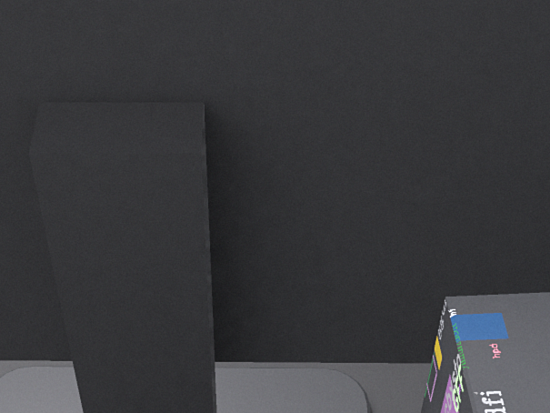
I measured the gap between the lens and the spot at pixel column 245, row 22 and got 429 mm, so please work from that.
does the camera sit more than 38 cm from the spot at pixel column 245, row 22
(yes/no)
Yes.

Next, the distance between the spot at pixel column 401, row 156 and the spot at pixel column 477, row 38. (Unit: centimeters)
6.9 cm.

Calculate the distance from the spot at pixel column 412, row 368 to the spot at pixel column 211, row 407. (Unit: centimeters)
27.7 cm.

